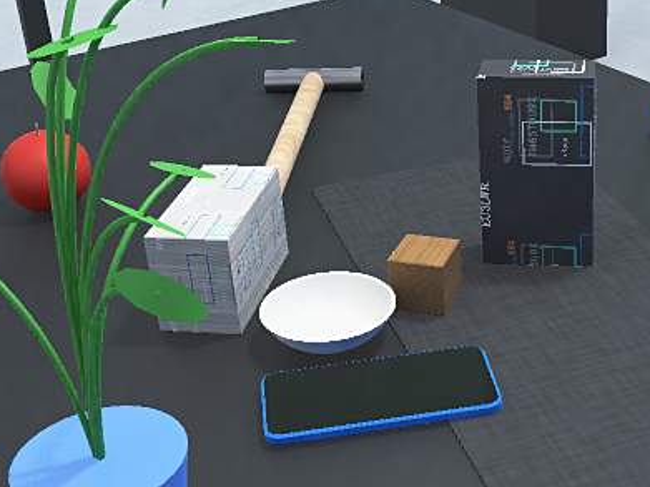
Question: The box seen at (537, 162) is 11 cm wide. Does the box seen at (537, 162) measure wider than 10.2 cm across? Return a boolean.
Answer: true

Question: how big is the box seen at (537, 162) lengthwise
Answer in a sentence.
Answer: The span of the box seen at (537, 162) along its longest direction is 20.8 cm.

